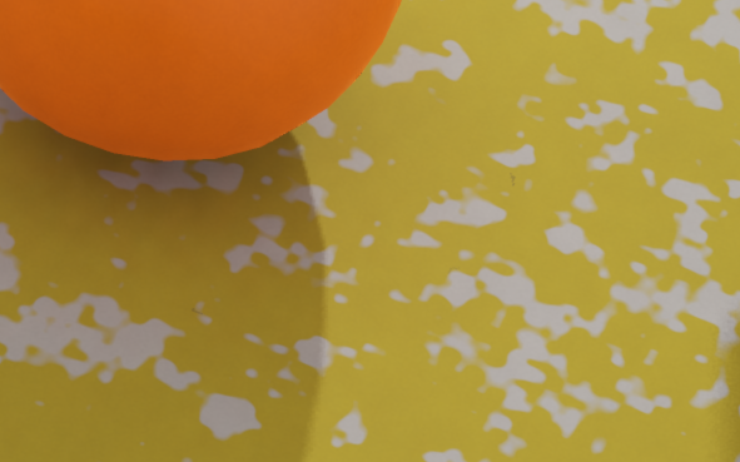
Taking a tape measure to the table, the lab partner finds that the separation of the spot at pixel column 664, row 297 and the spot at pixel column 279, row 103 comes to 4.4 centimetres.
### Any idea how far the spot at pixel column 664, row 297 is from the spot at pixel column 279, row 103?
From what you told me, 4.4 centimetres.

